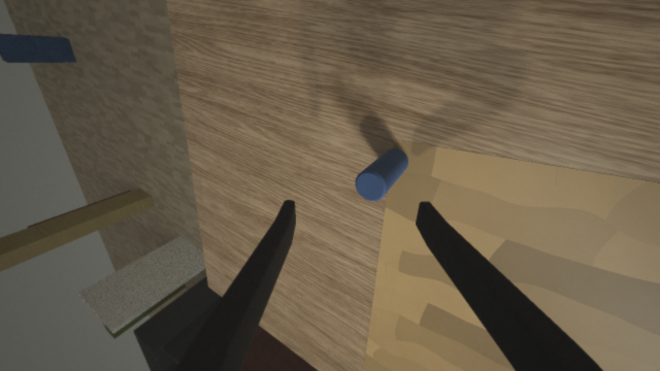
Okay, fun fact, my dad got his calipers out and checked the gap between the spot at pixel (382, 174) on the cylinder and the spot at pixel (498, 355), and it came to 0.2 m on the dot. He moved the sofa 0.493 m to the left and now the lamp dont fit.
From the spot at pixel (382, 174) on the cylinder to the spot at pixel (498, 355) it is 0.2 m.
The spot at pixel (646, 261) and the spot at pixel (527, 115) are 0.107 m apart.
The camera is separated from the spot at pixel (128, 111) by 2.038 m.
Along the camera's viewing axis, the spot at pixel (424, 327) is 0.251 m out.
